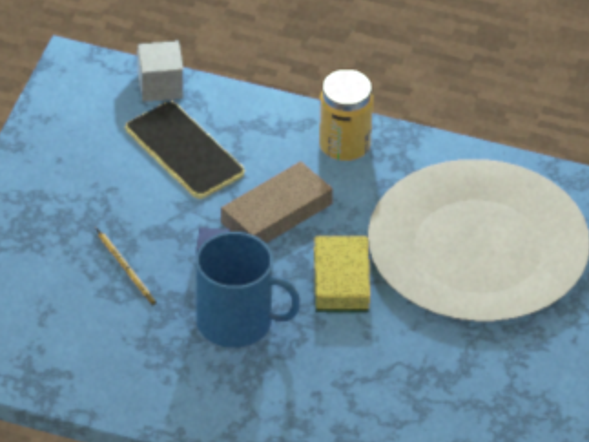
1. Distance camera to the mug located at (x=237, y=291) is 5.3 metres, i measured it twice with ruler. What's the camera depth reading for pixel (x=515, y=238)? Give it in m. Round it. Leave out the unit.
5.5
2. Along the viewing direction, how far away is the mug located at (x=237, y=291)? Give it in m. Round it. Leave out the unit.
5.3
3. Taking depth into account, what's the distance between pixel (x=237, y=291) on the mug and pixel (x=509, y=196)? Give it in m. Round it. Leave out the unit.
0.5
